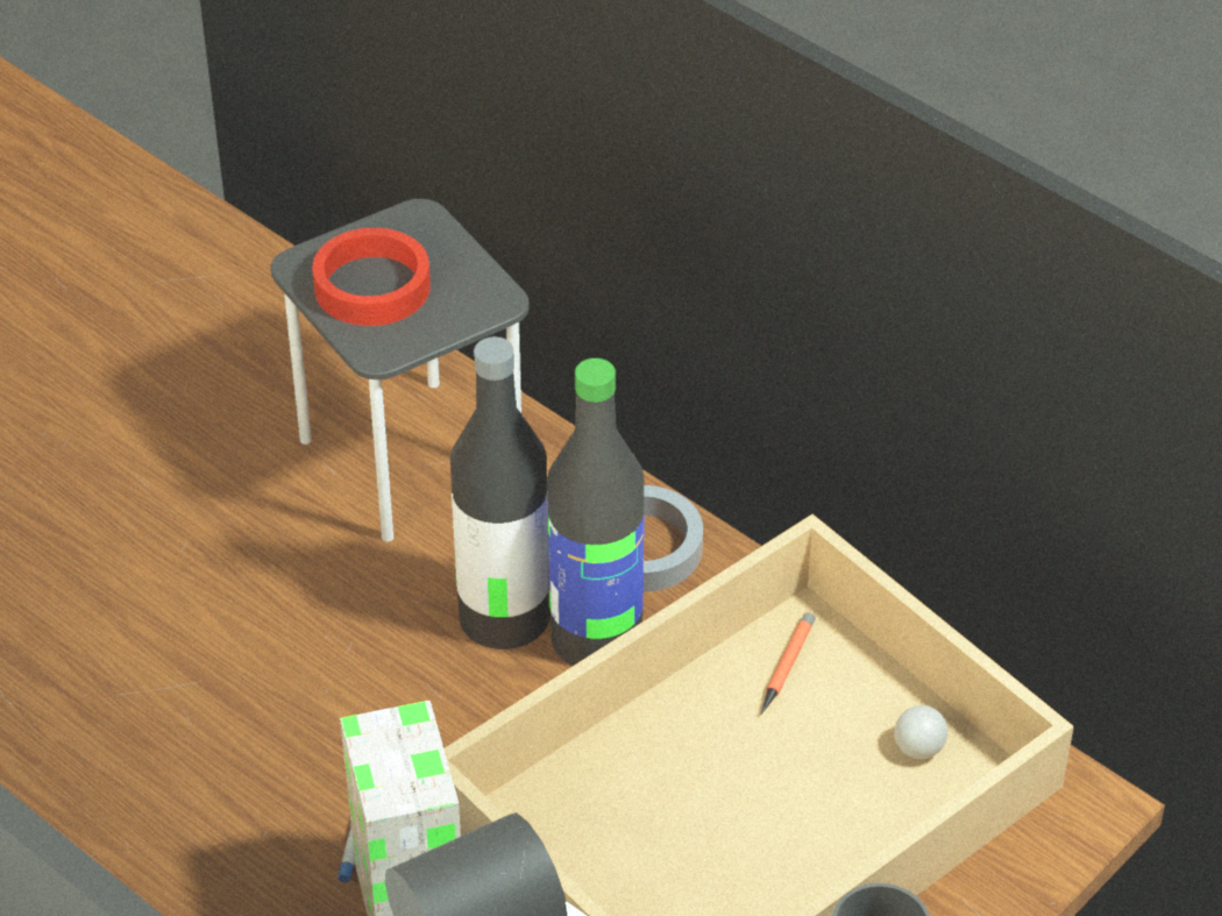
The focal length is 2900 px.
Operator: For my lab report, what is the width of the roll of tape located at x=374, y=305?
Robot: 0.09 m
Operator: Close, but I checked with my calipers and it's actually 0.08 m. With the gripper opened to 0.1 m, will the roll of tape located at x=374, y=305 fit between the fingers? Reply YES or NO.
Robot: YES
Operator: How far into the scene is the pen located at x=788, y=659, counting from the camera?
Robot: 2.04 m
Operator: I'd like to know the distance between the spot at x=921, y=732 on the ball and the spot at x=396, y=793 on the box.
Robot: 0.39 m
